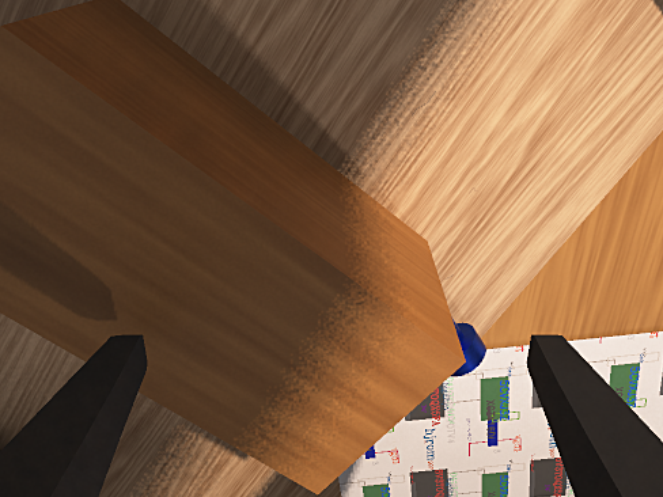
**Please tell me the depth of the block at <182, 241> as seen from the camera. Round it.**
15 cm

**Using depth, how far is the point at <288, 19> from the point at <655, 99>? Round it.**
12 cm

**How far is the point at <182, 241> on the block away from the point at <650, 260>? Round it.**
17 cm

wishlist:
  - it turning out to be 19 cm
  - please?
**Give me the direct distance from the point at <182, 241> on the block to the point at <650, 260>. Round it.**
17 cm

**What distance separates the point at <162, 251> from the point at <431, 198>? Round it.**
10 cm

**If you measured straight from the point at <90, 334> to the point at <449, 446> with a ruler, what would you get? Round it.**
17 cm

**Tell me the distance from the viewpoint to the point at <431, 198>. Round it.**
22 cm

